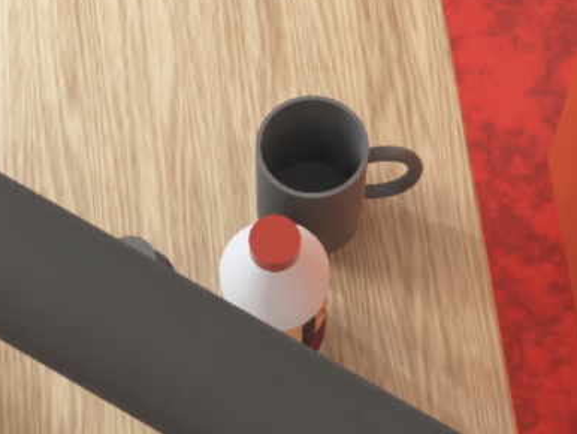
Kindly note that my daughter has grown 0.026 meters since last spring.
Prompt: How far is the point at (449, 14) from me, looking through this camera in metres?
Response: 2.141 meters.

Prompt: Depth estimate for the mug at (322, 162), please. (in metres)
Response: 1.203 meters.

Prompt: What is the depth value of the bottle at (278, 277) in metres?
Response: 1.029 meters.

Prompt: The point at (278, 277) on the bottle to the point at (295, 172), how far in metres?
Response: 0.185 meters.

